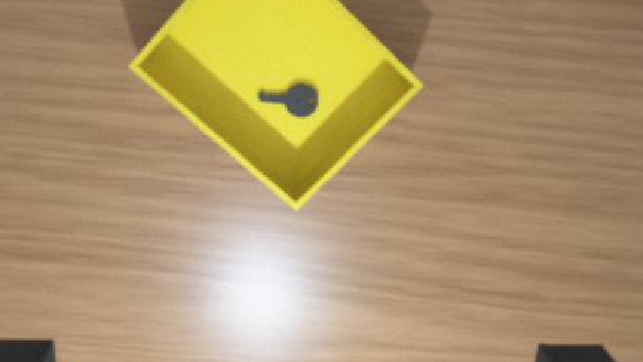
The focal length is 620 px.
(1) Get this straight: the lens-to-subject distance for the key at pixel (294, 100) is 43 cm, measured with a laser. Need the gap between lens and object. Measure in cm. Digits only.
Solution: 43
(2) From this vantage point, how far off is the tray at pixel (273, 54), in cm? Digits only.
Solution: 42.1
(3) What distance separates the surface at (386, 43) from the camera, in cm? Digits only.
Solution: 42.9
